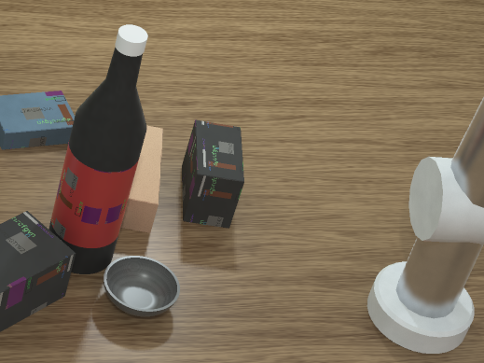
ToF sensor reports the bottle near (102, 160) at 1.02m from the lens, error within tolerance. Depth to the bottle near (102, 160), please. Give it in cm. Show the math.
Depth = 102.0 cm (from the question)
Answer: 102.0 cm
